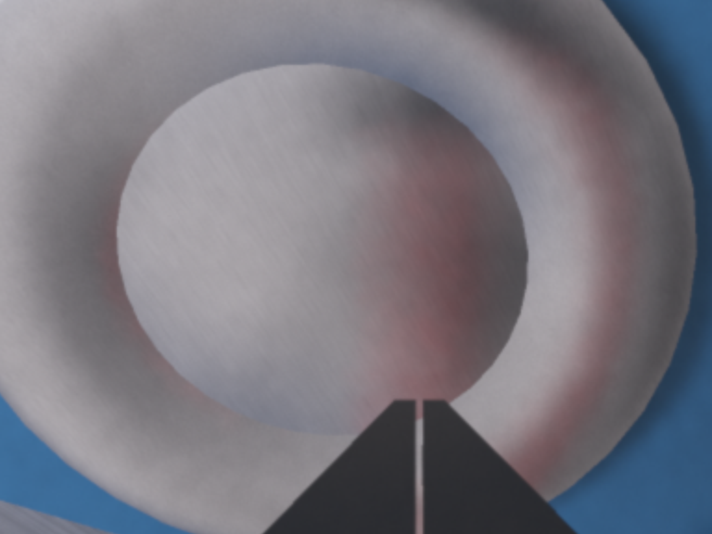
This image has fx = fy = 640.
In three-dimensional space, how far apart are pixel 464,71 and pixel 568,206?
Around 2.2 in.
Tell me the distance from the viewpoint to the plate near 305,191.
Around 8.5 in.
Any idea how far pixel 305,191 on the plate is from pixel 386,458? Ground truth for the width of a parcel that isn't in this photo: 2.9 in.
Around 5.3 in.
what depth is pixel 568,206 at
Around 7.9 in.
